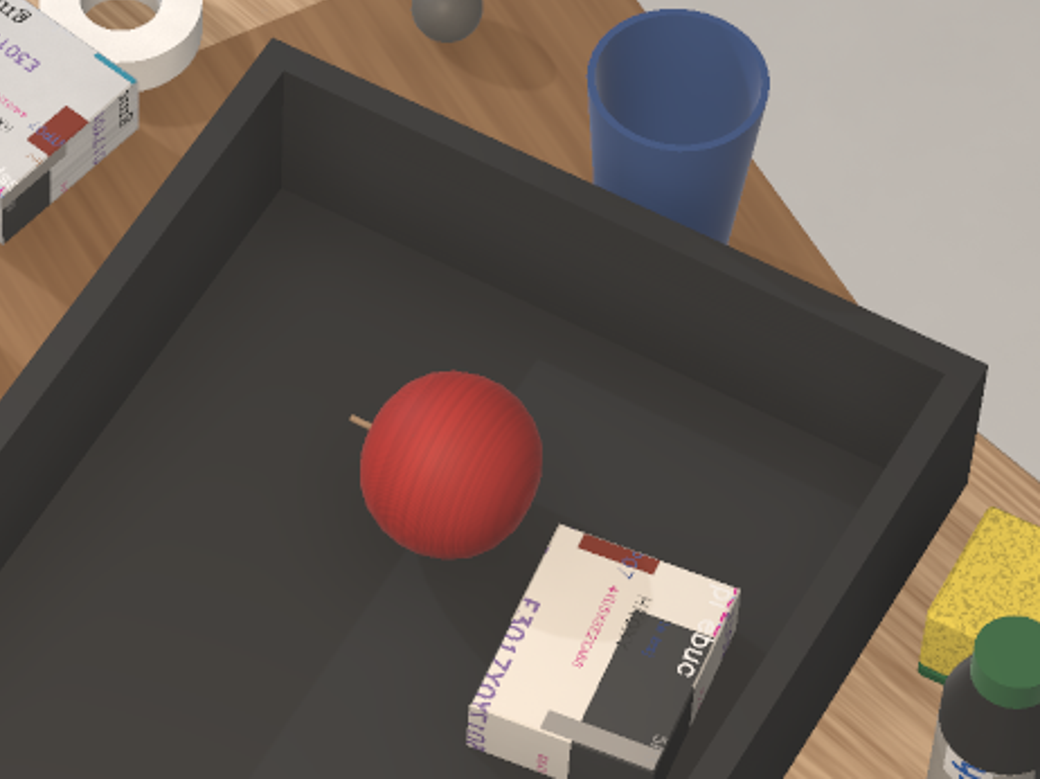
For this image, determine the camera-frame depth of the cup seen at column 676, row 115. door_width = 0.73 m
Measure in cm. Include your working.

Real span ≈ 6.3 cm
Opposite edges: (587, 93), (754, 139)
Span in the image = √((754 - 587)² + (139 - 93)²) = 173 px
Focal length ≈ 6200 px
Depth = focal length · real span / span in the image = 6200 · 6.3 / 173 = 225.8 cm
